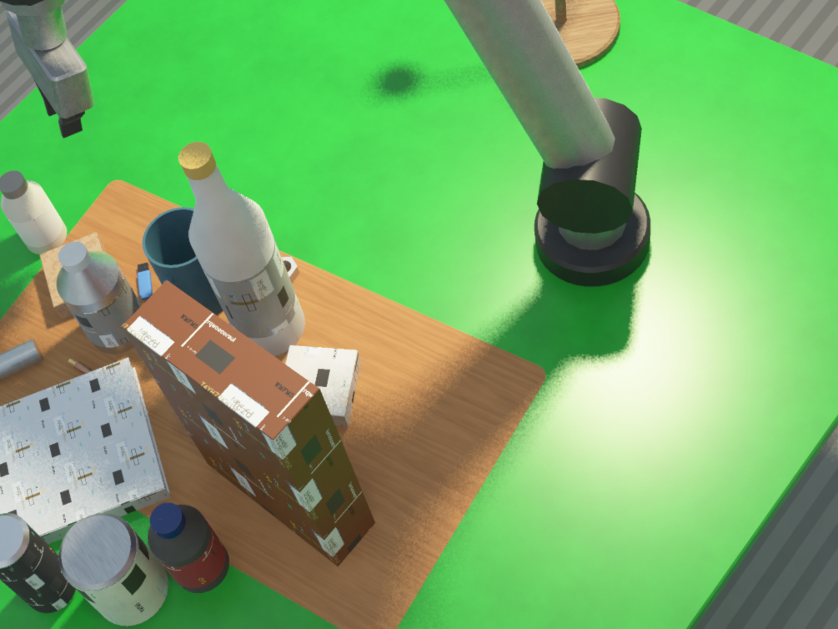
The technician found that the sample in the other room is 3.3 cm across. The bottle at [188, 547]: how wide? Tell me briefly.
roughly 5.5 cm

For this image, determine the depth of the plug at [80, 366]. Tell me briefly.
The camera is 143.7 cm from the plug at [80, 366].

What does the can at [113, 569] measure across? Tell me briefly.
Probably around 7.1 cm.

